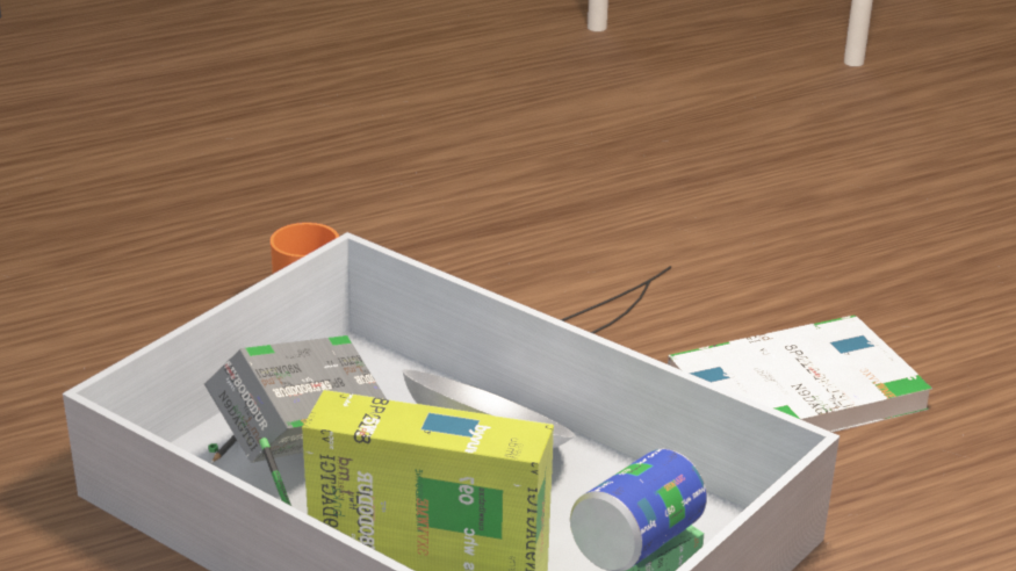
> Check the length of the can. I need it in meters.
0.12 metres
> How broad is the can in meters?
0.07 metres
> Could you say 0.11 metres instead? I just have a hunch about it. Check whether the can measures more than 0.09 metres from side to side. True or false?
false
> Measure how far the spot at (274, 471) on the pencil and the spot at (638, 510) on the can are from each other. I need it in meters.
0.35 metres
